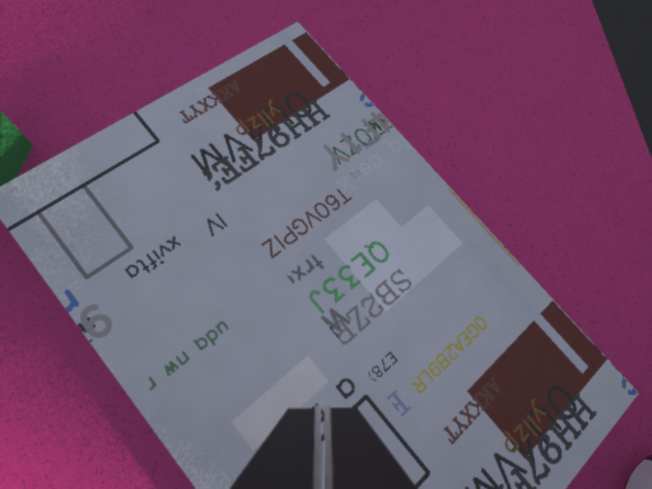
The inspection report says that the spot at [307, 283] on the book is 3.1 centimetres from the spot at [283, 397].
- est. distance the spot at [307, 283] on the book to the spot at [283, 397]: 3.1 centimetres
